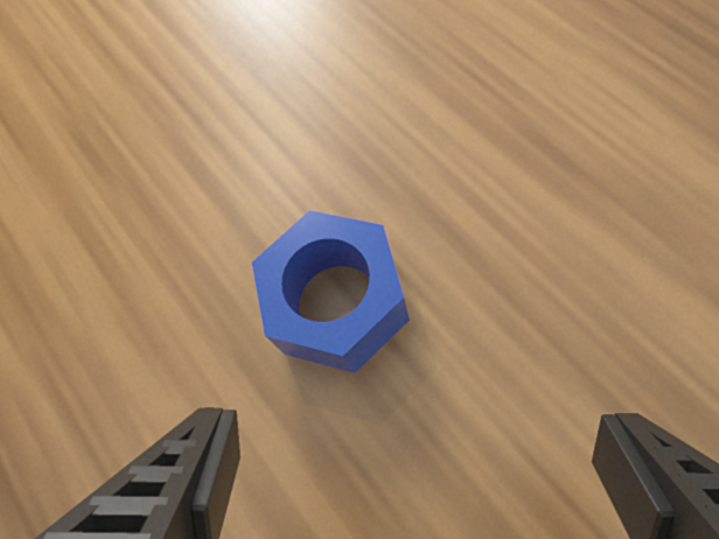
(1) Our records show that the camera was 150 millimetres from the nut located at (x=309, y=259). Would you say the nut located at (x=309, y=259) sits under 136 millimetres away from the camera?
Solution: No.
